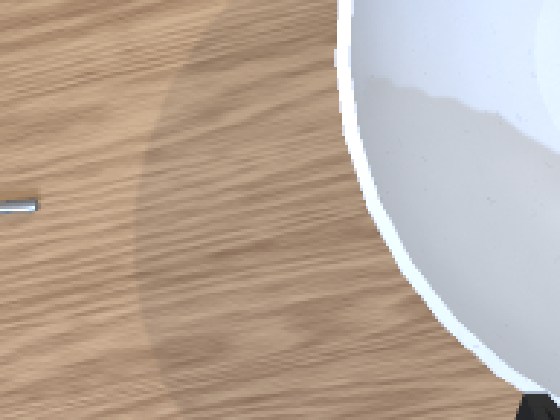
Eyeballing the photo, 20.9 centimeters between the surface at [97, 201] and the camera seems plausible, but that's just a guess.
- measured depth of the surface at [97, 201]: 25.7 centimeters
